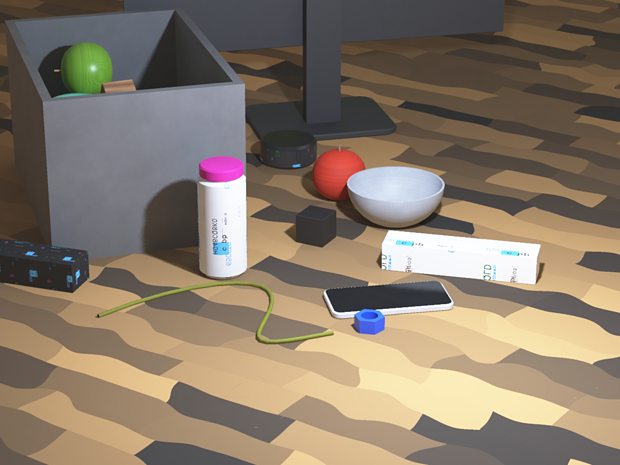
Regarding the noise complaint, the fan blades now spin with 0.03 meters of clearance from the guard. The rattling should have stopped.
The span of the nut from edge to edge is 0.04 meters.
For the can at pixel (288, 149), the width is 0.08 meters.
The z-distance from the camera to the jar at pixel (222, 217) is 2.13 meters.
